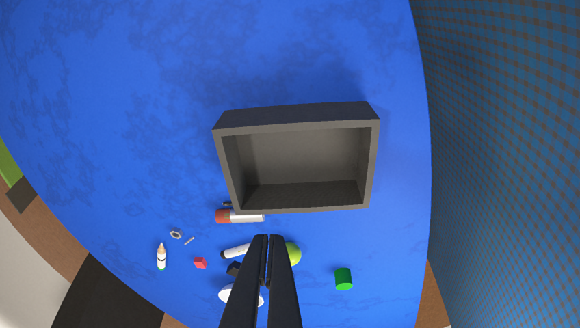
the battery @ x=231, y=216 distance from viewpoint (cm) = 33.4
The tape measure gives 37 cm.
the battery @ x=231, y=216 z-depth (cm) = 37
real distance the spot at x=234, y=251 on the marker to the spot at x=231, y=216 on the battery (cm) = 10.3
